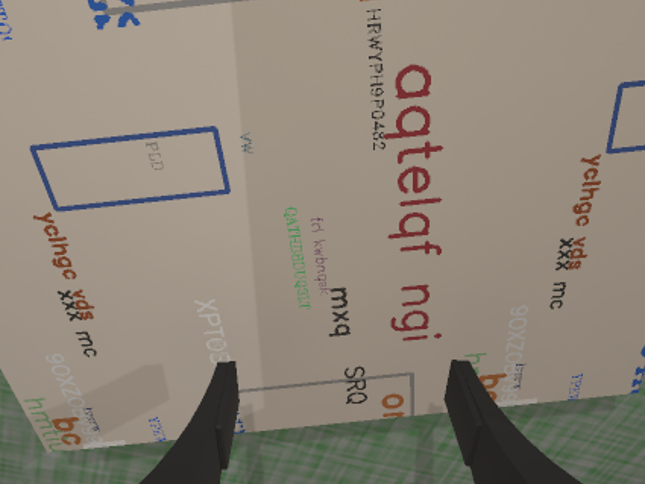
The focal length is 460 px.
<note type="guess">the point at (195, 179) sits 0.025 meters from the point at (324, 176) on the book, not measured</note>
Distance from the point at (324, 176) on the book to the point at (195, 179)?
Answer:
0.036 meters.
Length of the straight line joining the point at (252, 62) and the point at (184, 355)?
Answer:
0.1 meters.
